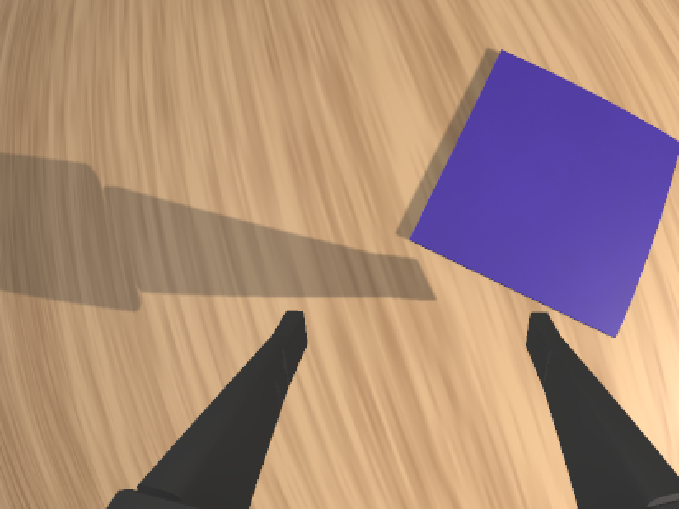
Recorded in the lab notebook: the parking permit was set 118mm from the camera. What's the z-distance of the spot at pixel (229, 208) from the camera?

approximately 216mm

